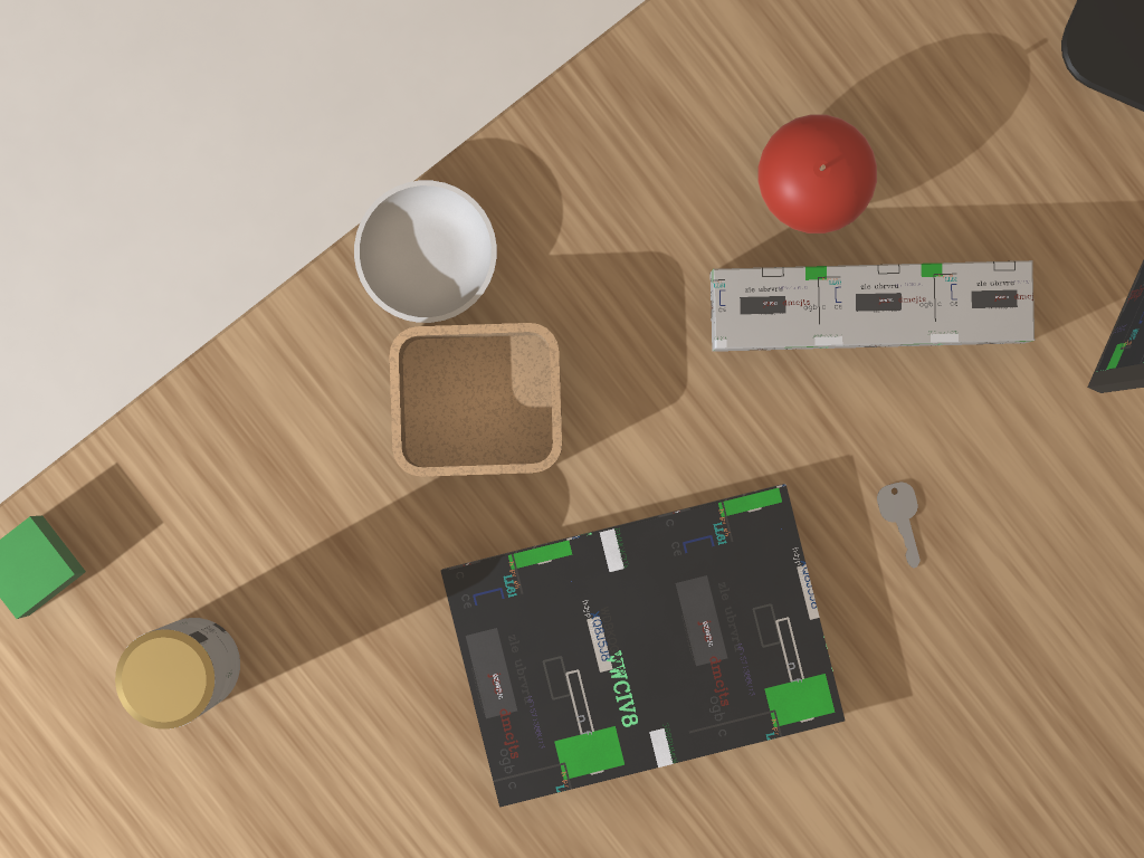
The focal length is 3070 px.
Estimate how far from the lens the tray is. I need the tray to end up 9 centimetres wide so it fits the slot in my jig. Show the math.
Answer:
Physical span: about 9.4 cm
Edges: (392, 402), (560, 396)
Span in pixels = sqrt((560 - 392)^2 + (402 - 396)^2) = 168 px
Distance from the camera = focal length * physical span / span in pixels = 3070 * 9.4 / 168 = 171.8 cm
